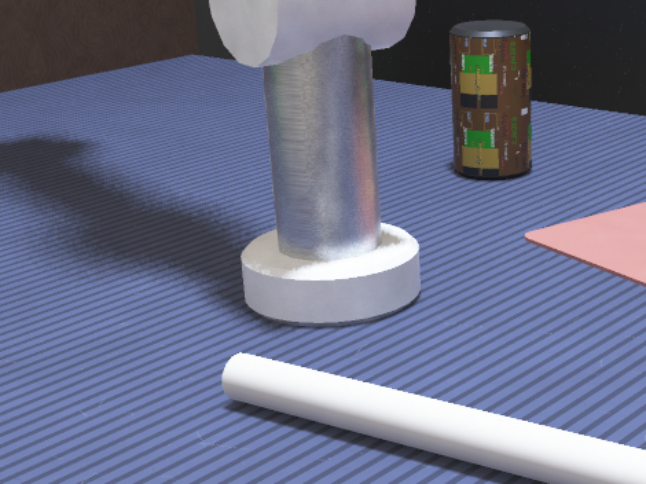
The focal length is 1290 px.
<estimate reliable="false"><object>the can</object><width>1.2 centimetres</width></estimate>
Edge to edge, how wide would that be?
6.4 centimetres
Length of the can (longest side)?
12.7 centimetres
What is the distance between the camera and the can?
103.8 centimetres
